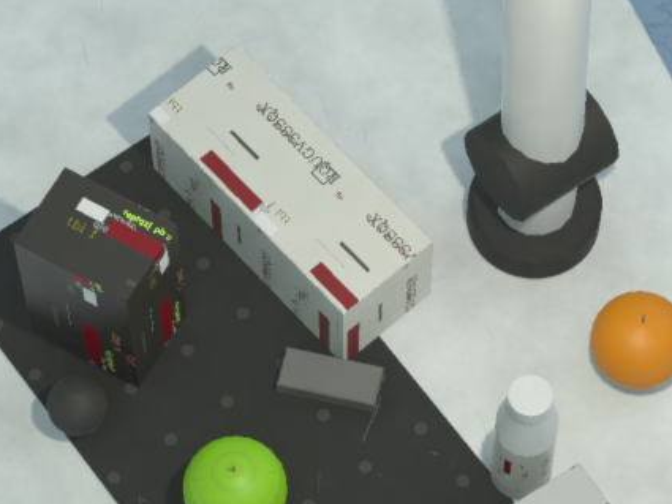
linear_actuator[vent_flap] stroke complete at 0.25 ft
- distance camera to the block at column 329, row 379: 8 ft
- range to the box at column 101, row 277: 7 ft
